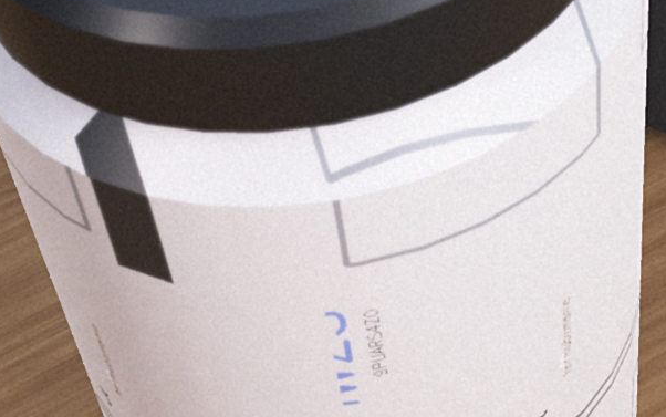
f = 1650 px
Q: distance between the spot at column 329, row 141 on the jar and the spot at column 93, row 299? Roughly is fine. About 0.04 m apart.
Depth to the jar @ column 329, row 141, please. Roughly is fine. Estimated at 0.16 m.
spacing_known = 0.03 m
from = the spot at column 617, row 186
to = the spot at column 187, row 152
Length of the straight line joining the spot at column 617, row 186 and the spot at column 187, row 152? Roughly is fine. The stated value is 0.03 m.
